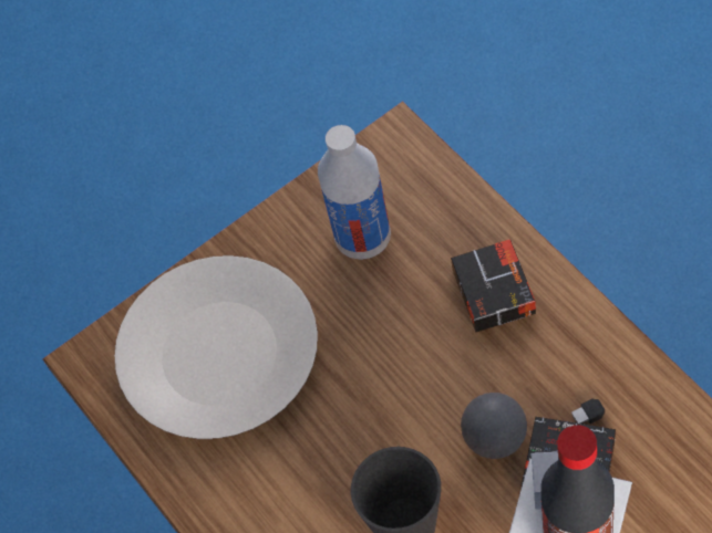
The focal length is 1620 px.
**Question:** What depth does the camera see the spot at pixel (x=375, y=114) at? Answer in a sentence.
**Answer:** In camera coordinates, the spot at pixel (x=375, y=114) has a depth of 9.2 ft.

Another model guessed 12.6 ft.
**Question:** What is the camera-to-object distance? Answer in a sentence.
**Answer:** The camera is separated from the spot at pixel (x=375, y=114) by 9.2 ft.

